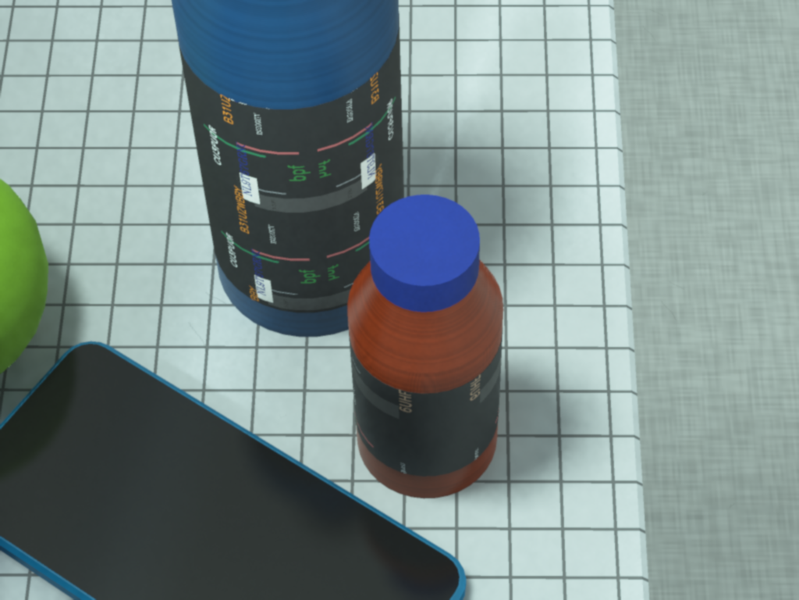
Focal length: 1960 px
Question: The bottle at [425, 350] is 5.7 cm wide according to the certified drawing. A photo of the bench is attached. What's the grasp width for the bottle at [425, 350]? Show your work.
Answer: Real size = 5.7 cm (from the question)
No estimate is needed, so the answer is 5.7 cm.
